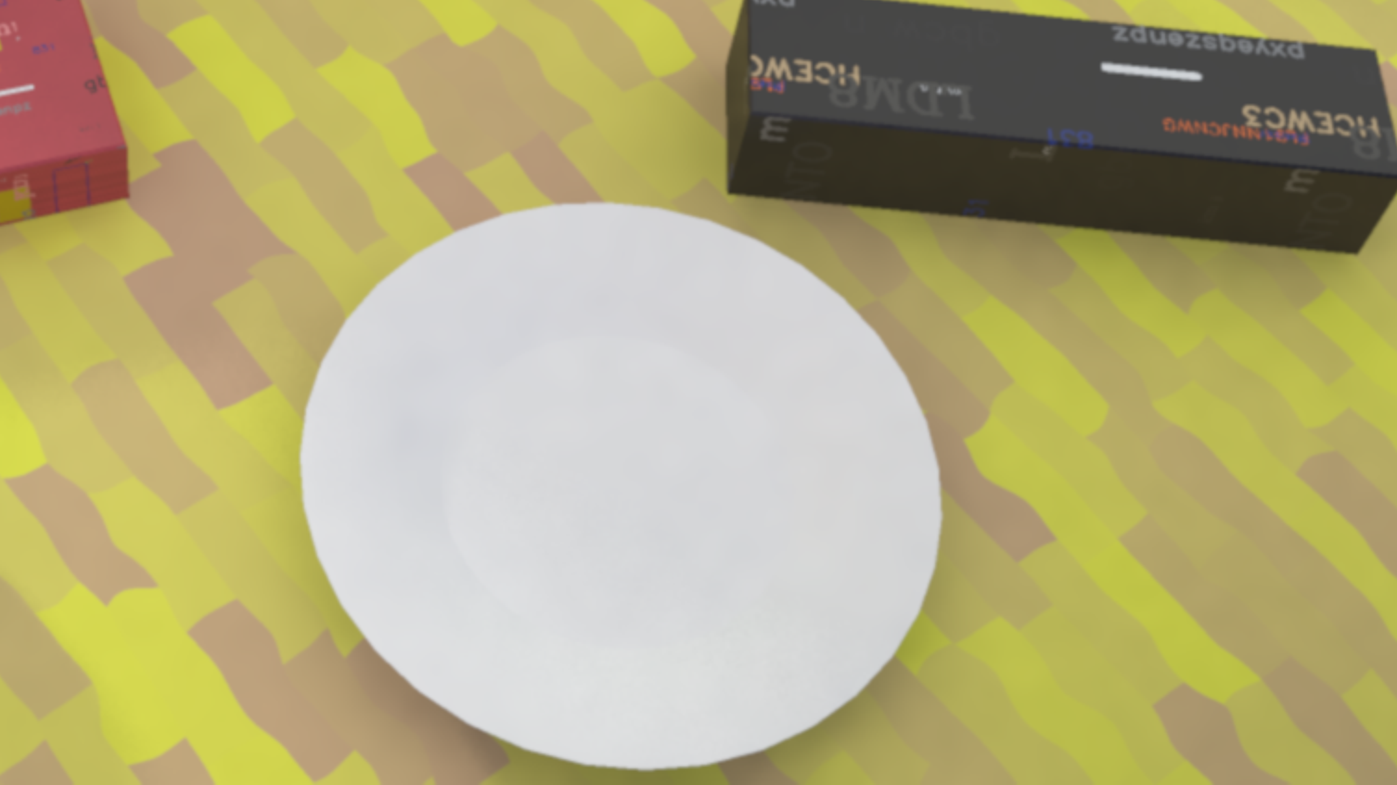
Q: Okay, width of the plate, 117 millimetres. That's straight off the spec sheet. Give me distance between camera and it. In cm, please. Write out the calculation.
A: Real size ≈ 11.7 cm, as given
Endpoints: (314, 384), (927, 588)
Size in the image = √((927 − 314)² + (588 − 384)²) = 646 px
Focal length ≈ 2420 px
Distance from the camera = focal length × real size / size in the image = 2420 × 11.7 / 646 = 43.8 cm
